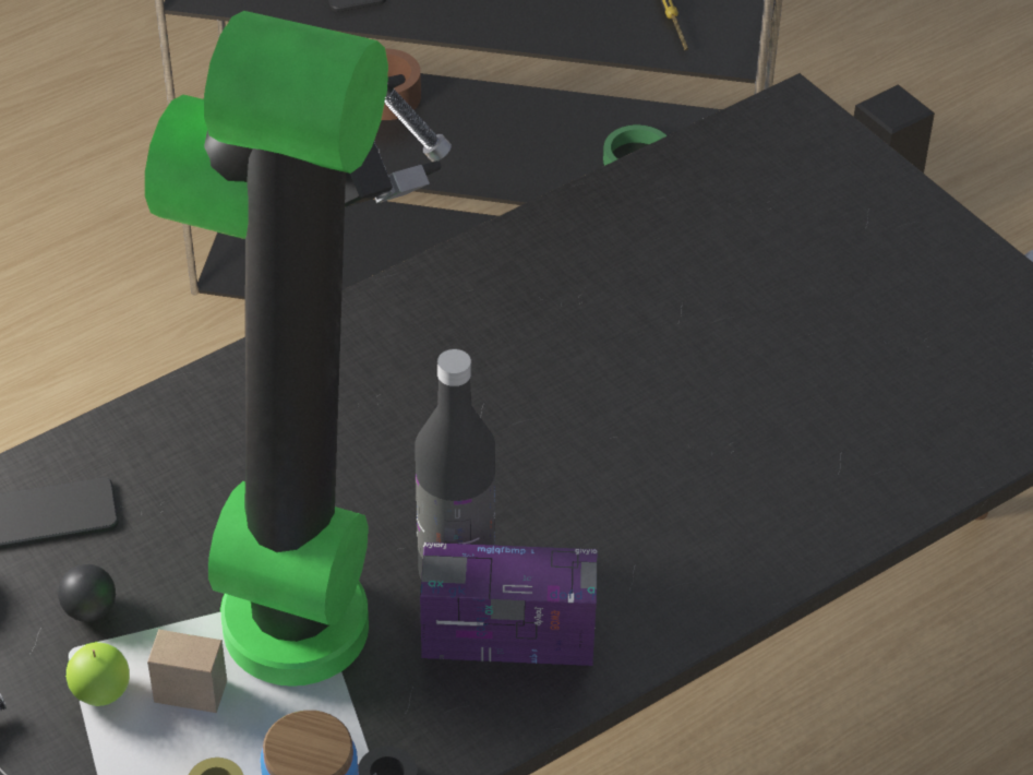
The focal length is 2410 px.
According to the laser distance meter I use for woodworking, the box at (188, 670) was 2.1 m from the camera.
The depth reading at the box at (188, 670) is 2.1 m.
